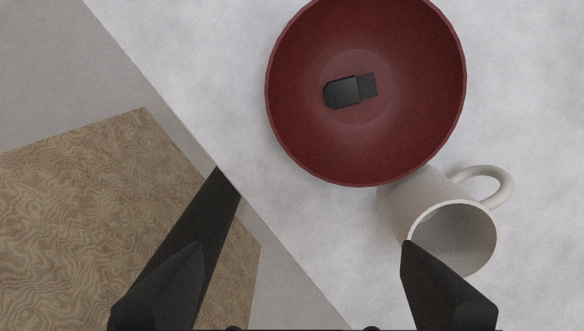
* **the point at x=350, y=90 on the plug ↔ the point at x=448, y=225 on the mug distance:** 15.9 centimeters.
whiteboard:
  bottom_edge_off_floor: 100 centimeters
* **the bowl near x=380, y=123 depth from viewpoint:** 34.8 centimeters.
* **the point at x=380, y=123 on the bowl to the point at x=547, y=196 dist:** 19.4 centimeters.
